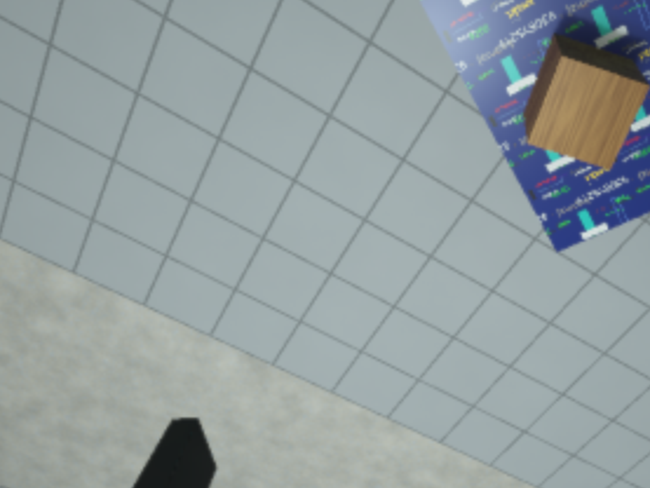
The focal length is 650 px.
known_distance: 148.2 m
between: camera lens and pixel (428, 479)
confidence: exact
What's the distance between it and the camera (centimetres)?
Roughly 148.2 cm. The 148.2 m figure must have the wrong number or unit.

